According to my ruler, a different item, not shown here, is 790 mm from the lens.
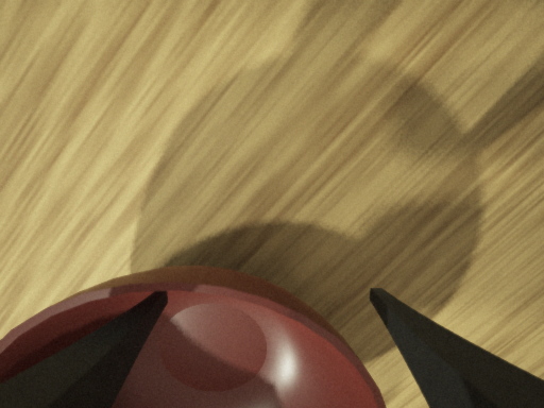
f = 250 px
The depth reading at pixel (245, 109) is 121 mm.
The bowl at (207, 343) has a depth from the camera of 149 mm.
